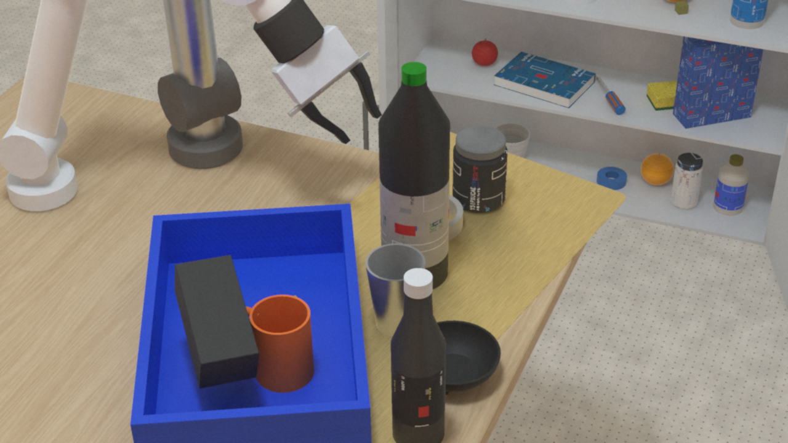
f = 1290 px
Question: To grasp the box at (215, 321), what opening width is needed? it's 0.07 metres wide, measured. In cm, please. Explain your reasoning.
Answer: True span ≈ 7.0 cm (as stated)
No estimate is needed, so the answer is 7.0 cm.
